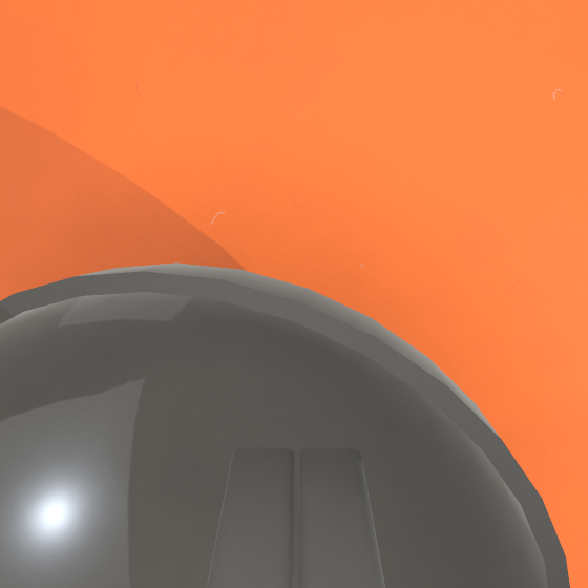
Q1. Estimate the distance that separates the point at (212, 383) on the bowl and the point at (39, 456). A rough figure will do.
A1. approximately 5 centimeters

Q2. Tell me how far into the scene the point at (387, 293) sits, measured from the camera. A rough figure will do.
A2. approximately 10 centimeters

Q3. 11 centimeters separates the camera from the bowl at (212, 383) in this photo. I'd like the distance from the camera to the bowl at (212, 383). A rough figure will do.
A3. 11 centimeters

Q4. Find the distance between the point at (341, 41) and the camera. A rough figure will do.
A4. approximately 8 centimeters

